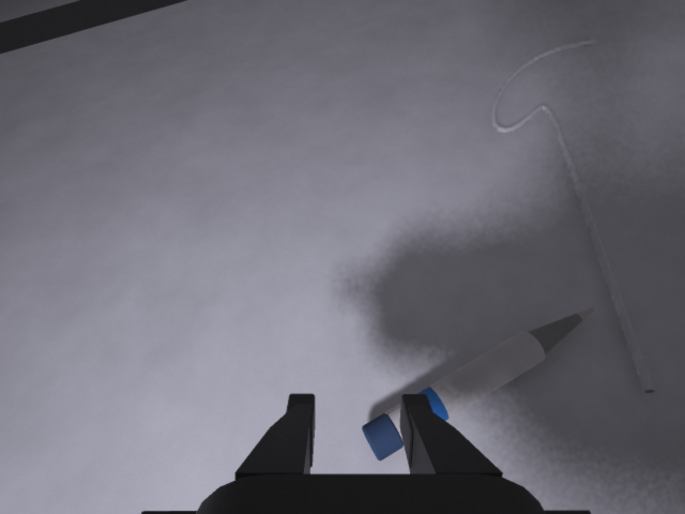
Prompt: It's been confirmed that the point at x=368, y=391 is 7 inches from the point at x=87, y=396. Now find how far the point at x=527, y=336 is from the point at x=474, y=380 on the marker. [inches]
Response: 1.6 inches

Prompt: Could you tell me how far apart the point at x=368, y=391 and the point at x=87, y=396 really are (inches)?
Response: 7 inches

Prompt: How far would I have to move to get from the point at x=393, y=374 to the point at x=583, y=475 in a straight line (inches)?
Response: 4 inches

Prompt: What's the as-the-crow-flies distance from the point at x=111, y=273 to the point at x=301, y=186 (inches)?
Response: 6.6 inches

